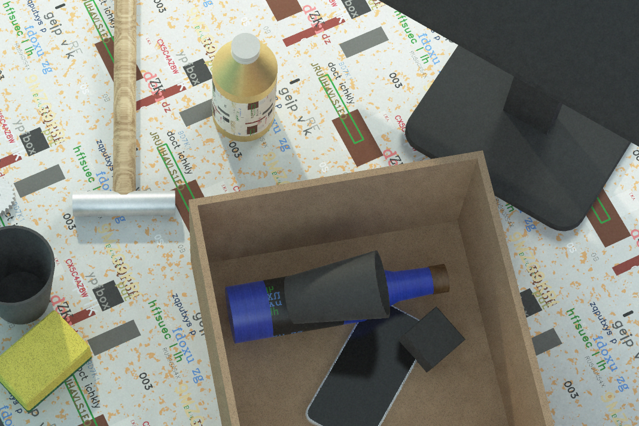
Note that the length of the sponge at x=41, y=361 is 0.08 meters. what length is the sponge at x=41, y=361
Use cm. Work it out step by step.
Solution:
Physical size ≈ 8.0 cm (from the question)
Answer: 8.0 cm
